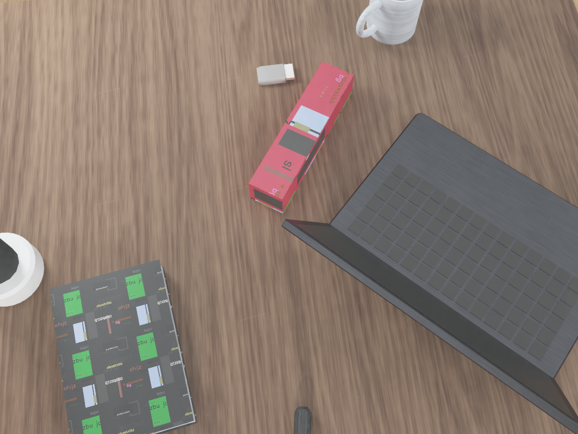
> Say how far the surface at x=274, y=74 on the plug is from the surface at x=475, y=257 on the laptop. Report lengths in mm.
358 mm
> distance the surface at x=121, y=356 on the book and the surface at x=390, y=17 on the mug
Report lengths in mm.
545 mm
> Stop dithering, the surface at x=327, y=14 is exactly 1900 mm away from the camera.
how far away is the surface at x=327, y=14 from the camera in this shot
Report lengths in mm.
1900 mm
